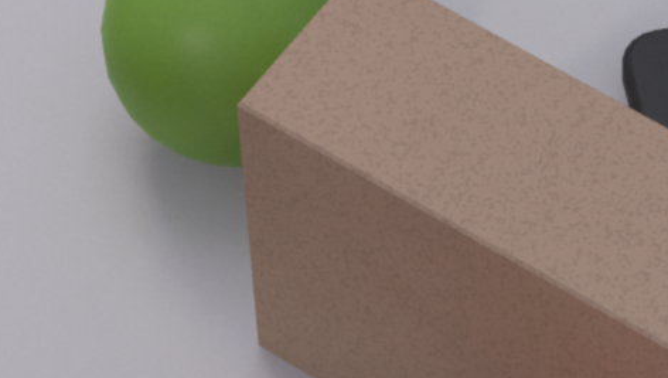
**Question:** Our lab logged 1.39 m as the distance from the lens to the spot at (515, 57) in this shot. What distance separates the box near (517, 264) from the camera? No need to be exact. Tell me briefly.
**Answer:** Depth: 1.35 m.

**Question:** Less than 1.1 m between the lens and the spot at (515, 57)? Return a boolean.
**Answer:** False

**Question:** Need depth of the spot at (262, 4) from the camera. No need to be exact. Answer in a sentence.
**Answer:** It's 1.47 m away.

